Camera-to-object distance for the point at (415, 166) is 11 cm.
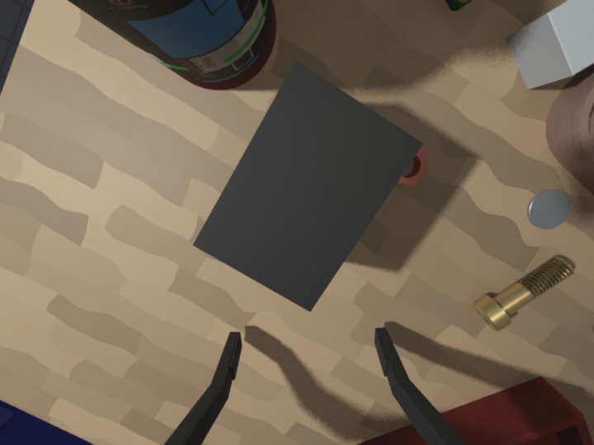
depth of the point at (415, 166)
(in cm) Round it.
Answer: 11 cm
